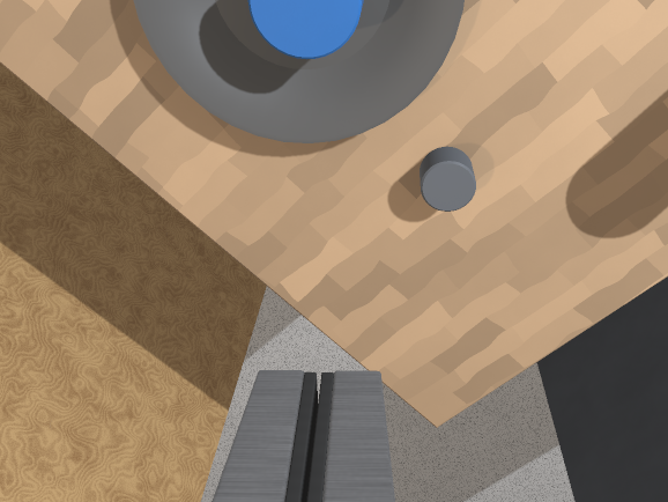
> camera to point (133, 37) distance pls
Around 390 millimetres
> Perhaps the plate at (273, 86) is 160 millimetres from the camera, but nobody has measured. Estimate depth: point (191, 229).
Around 1099 millimetres
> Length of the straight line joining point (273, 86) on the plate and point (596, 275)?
Around 239 millimetres
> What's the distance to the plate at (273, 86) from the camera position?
Around 388 millimetres
